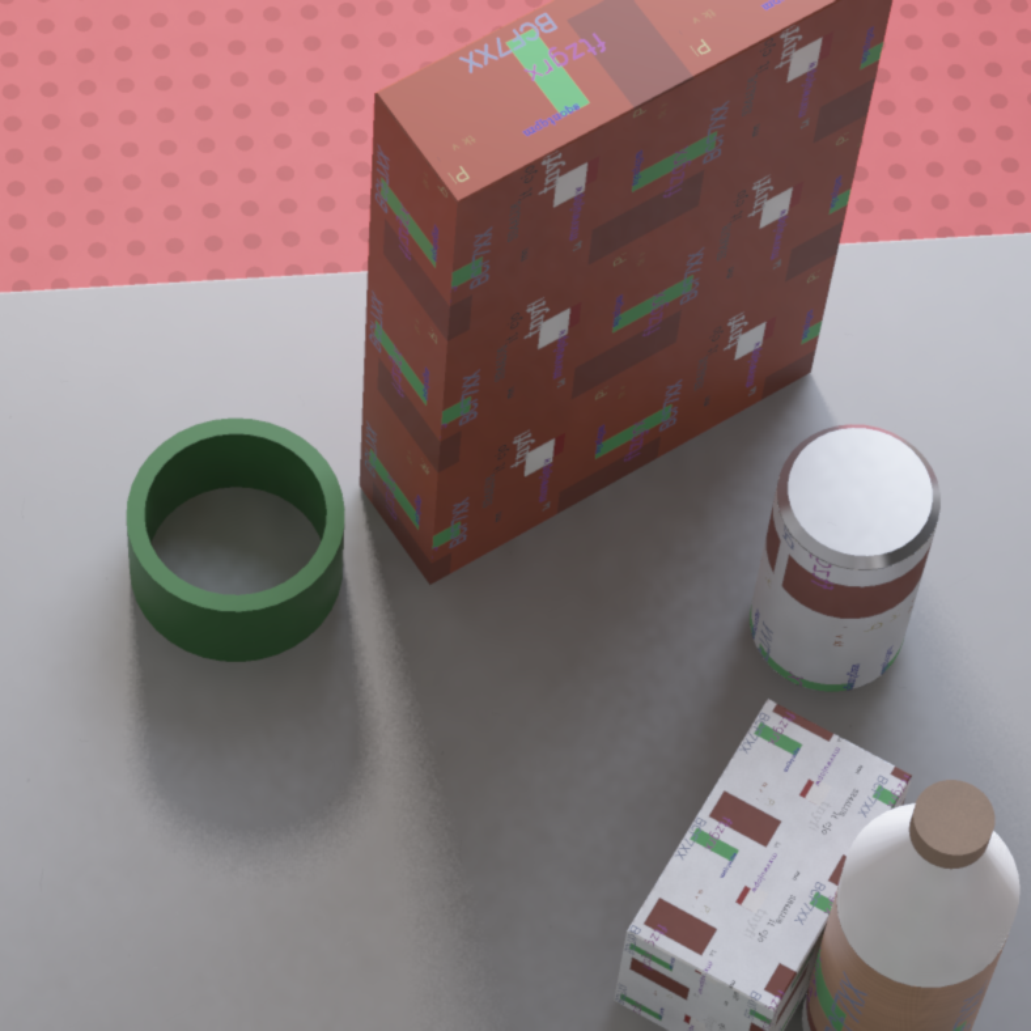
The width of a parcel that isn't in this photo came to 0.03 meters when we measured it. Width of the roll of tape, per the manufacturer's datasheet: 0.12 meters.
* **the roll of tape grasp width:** 0.12 meters
